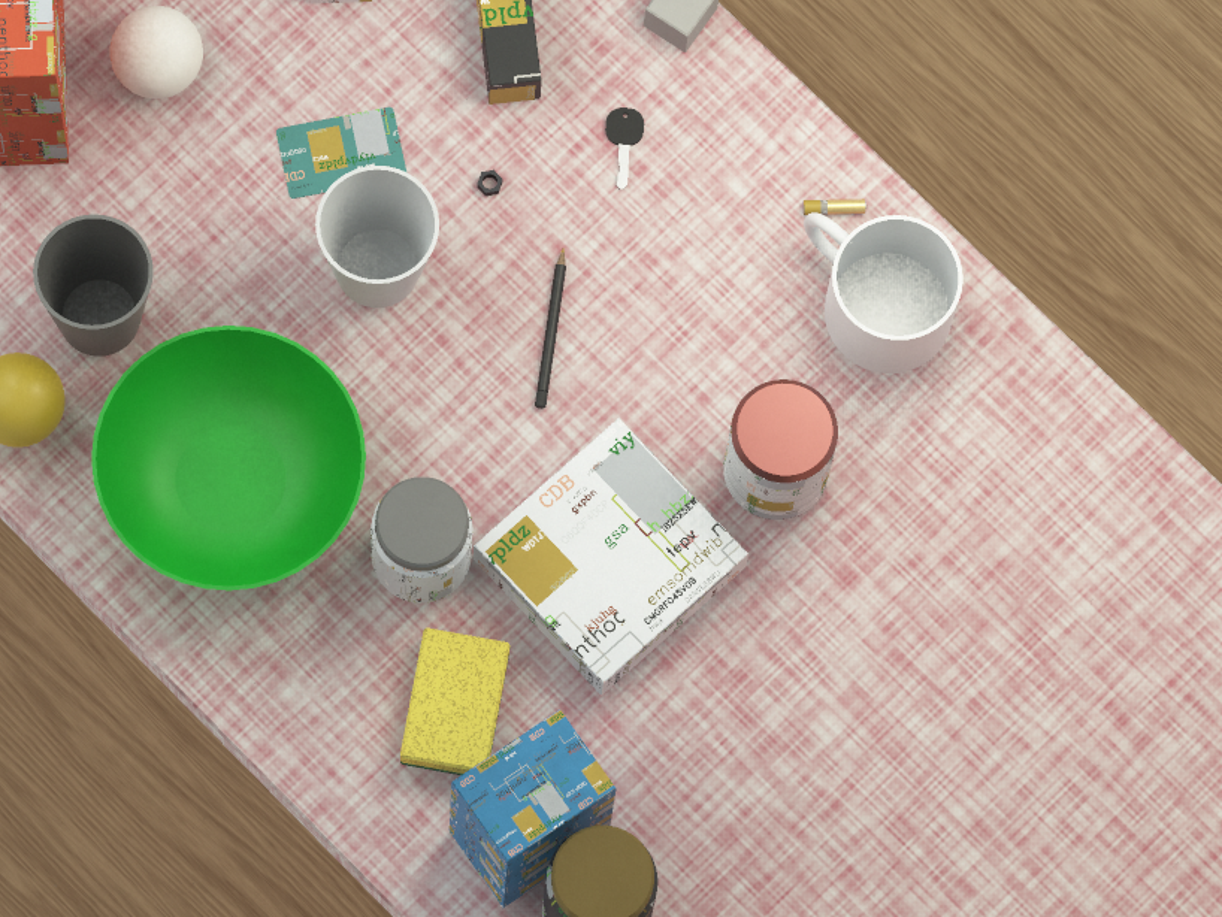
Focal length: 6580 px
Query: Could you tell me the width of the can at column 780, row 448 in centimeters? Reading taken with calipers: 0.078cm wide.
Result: That 0.078cm doesn't fit this picture. I'd estimate 7cm.
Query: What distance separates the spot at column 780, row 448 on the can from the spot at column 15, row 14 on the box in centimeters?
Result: 61cm
